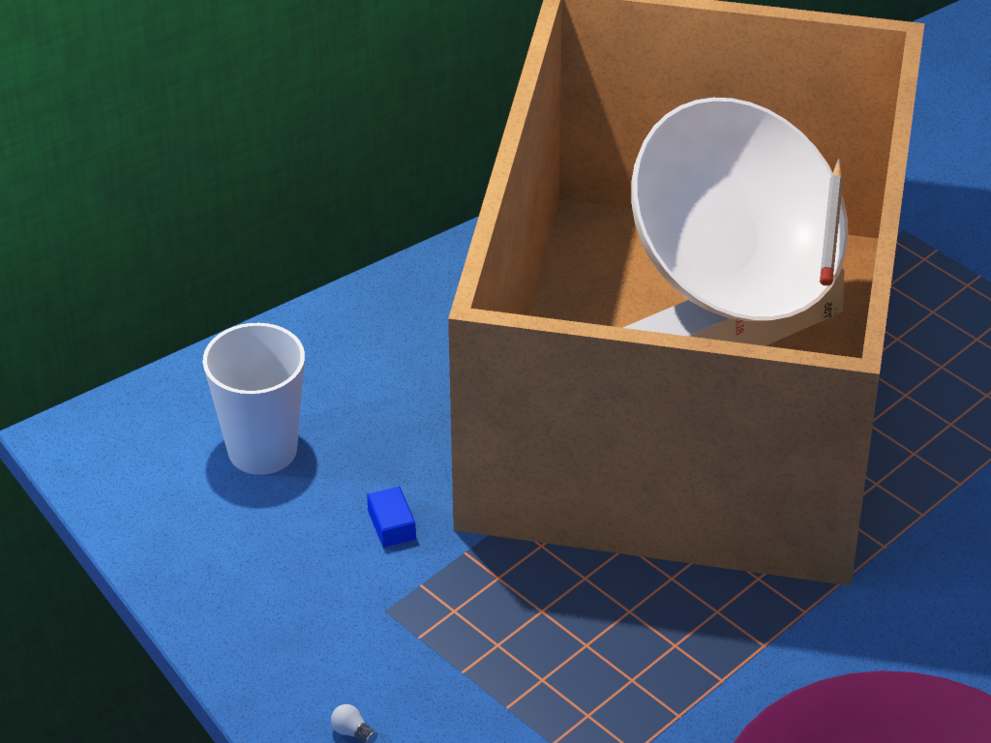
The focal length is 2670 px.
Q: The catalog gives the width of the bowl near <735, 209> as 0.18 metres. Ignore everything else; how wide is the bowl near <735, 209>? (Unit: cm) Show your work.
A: Actual size ≈ 18.0 cm (from the question)
There's nothing to calculate: the width is 18.0 cm.
